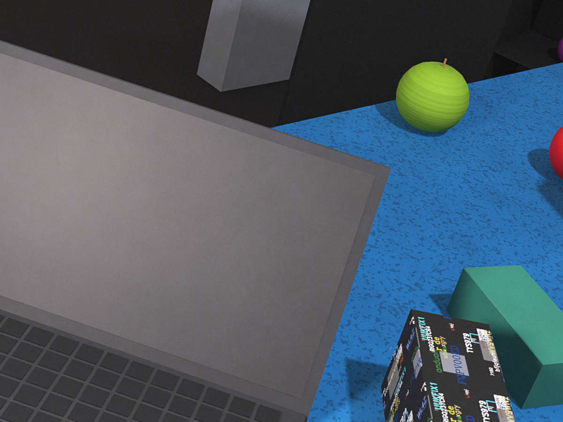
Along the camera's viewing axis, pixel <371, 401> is 0.782 meters out.
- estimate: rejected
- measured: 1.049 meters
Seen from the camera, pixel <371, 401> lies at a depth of 1.049 meters.
